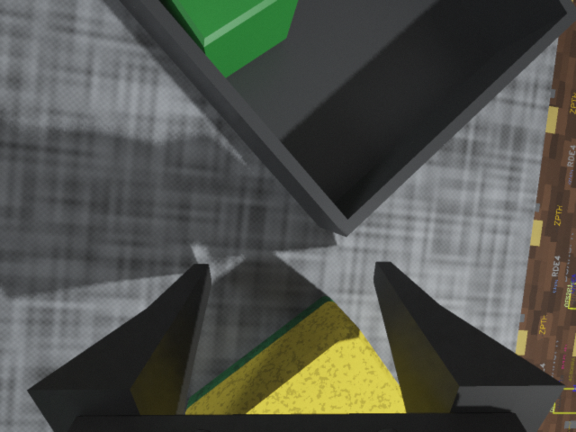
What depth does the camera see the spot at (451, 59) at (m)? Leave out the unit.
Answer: 0.135
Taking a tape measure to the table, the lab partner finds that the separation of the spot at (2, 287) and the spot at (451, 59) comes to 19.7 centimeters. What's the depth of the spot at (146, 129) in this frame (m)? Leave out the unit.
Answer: 0.12
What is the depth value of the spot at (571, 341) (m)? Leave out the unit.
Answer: 0.965
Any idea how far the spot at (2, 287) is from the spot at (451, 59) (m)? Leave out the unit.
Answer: 0.197
